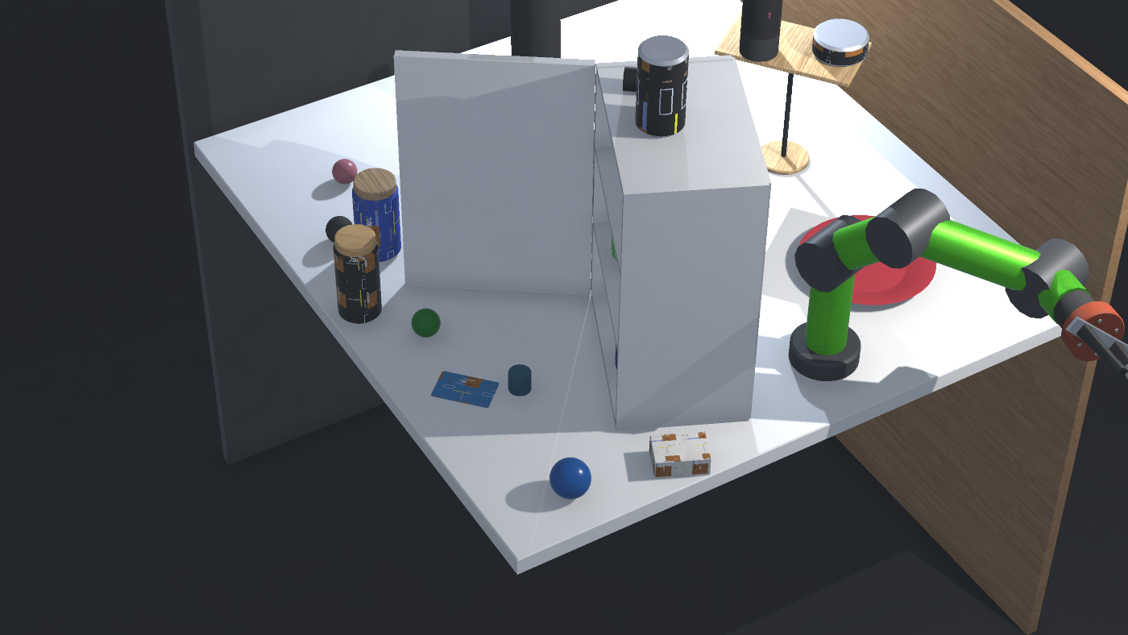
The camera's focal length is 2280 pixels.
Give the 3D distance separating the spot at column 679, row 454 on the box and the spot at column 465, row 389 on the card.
Approx. 1.1 ft
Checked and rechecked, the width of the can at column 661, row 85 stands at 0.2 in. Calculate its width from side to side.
0.2 in can't be right. It looks like about 0.2 ft.
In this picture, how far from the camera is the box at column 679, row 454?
Approx. 10.2 ft
